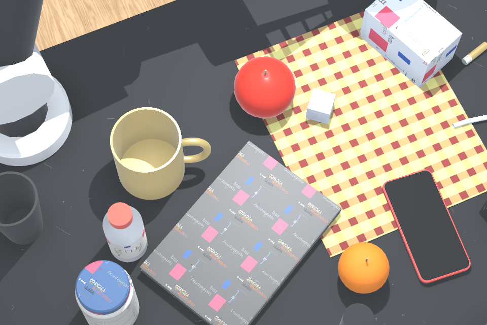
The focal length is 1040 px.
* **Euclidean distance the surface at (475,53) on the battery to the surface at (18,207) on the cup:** 0.66 m
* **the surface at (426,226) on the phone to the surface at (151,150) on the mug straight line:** 0.38 m
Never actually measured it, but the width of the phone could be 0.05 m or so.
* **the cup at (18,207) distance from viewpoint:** 1.36 m
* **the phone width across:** 0.07 m
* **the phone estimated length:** 0.15 m
